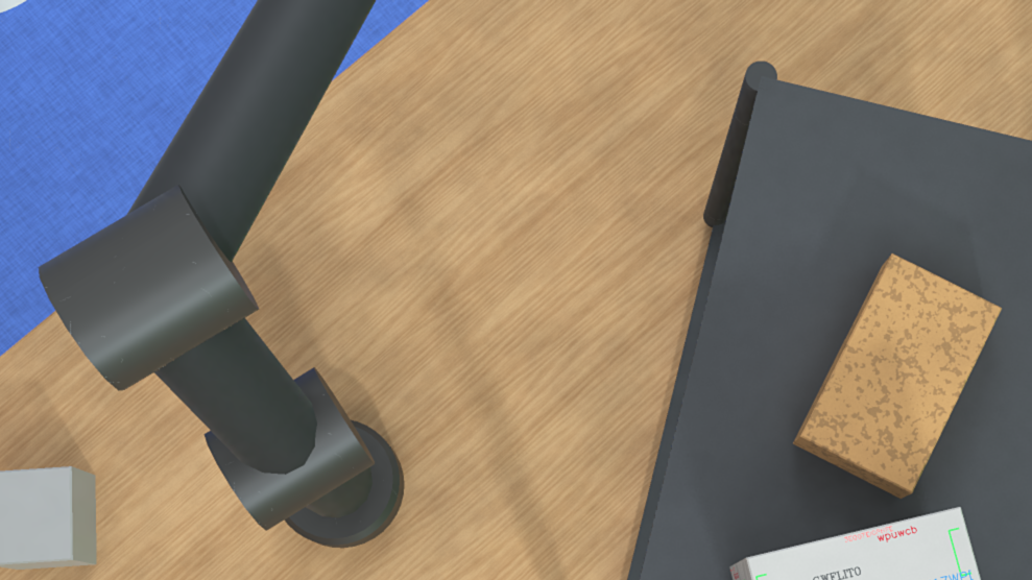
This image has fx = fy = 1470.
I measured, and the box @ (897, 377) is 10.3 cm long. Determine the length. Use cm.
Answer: 10.3 cm
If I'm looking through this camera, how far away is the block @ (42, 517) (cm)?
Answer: Approximately 89.6 cm
